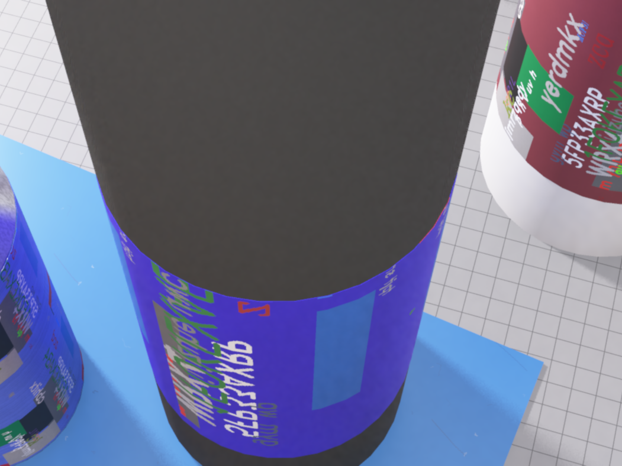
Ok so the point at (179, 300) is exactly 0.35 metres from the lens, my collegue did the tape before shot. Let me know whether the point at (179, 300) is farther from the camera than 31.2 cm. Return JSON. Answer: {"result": true}
